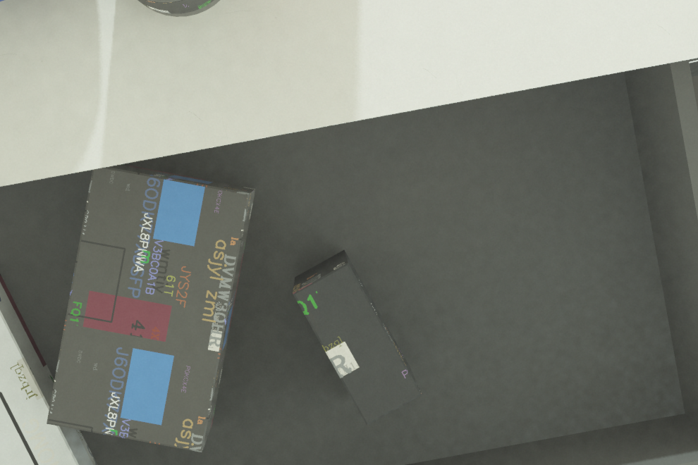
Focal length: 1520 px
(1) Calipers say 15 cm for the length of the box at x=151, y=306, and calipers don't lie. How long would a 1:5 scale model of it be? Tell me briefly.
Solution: Going by the figure you gave, it's 3 cm.
